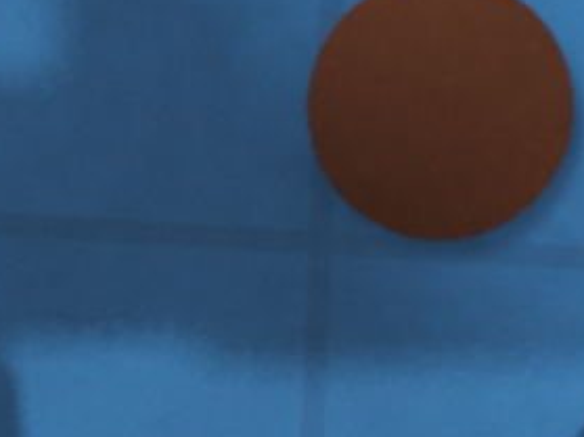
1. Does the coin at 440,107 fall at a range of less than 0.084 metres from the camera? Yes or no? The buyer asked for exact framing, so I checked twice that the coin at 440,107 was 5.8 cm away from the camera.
Yes
